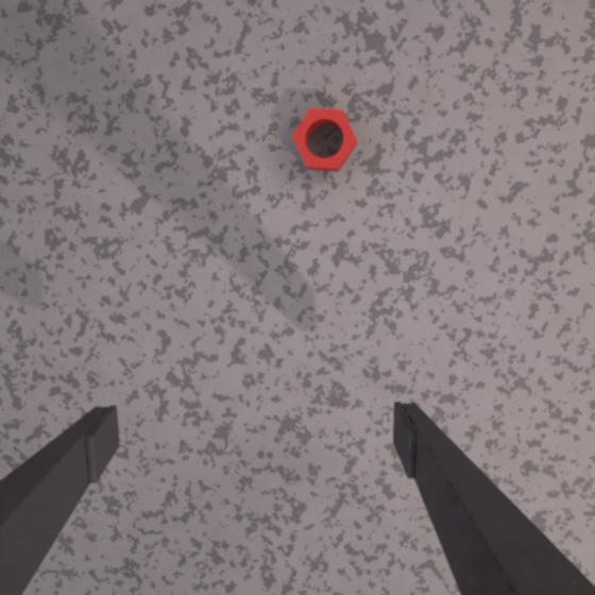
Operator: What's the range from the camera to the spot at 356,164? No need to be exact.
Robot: 8 inches
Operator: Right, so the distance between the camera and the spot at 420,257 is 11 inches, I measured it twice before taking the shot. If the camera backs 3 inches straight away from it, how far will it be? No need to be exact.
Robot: 14 inches
